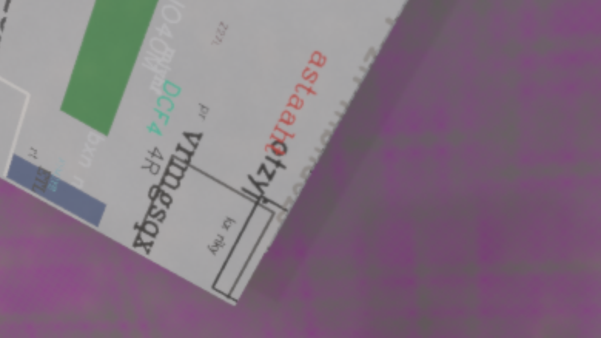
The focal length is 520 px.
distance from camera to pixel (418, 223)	11.9 cm
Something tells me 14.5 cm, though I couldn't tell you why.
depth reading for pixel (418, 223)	11.9 cm
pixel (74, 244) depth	14 cm
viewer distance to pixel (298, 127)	9.1 cm
